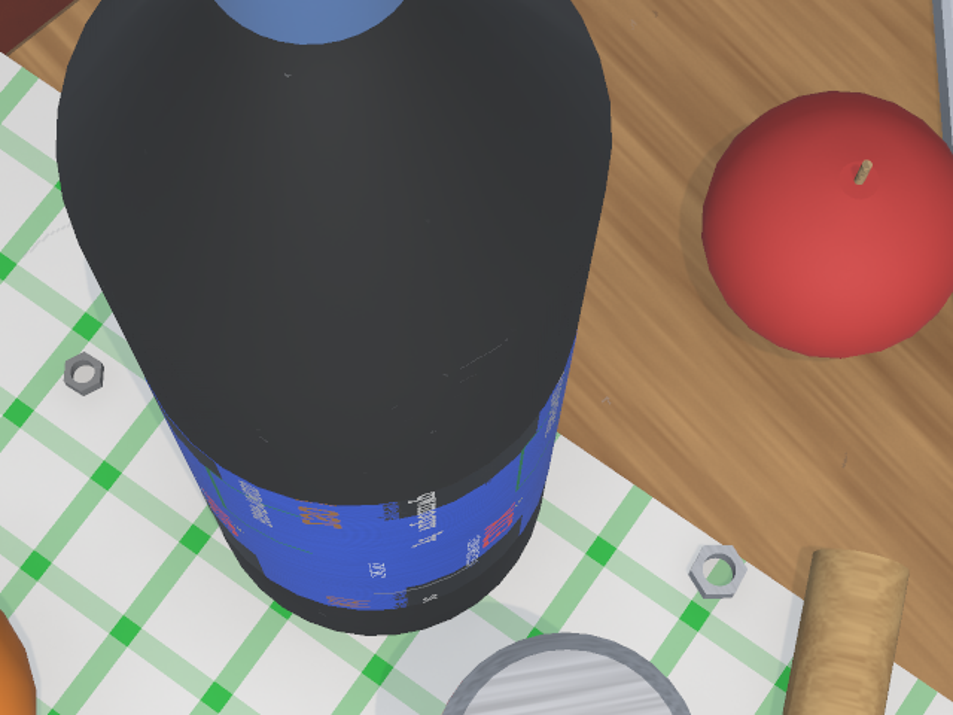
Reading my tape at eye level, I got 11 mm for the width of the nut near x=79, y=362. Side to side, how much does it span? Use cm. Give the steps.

Actual span ≈ 1.1 cm (your figure)
So the width is 1.1 cm.
